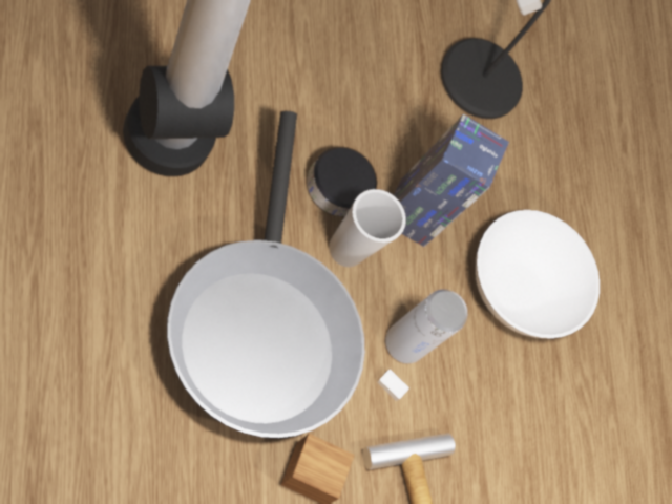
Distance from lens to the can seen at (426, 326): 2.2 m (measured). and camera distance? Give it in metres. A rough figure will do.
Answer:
2.2 m
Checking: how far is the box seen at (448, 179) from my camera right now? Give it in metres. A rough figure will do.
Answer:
roughly 2.2 m
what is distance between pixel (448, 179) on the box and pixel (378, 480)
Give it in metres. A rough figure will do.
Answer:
roughly 0.5 m
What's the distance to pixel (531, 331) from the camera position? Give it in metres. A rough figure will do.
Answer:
roughly 2.4 m
